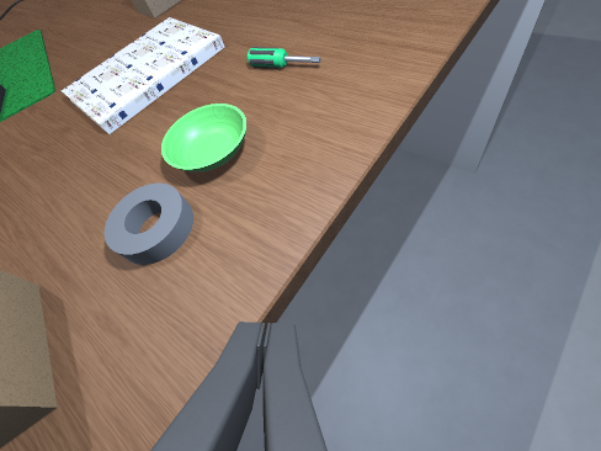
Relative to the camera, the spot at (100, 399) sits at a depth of 20 centimetres.
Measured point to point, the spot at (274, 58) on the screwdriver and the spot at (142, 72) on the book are 17 centimetres apart.
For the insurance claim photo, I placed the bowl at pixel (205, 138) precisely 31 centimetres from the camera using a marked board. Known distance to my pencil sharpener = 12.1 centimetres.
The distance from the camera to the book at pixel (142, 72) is 38.3 centimetres.
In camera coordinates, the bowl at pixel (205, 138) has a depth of 31 centimetres.
